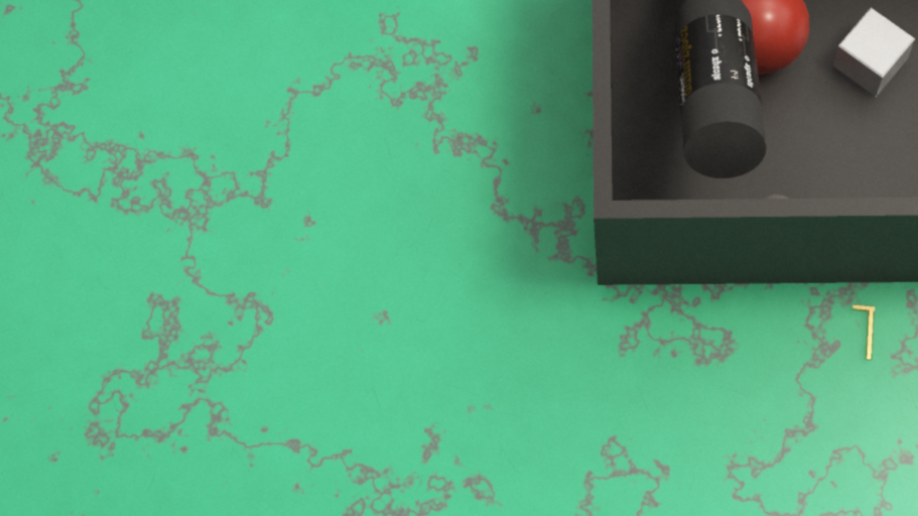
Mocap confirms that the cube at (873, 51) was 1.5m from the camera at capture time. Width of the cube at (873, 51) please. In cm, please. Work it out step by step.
Depth = 150.0 cm, as given
Edges: (849, 33), (897, 70)
Size in the image = √((897 - 849)² + (70 - 33)²) = 61 px
Focal length ≈ 1800 px
Actual size = depth × size in the image / focal length = 150.0 × 61 / 1800 = 5.1 cm
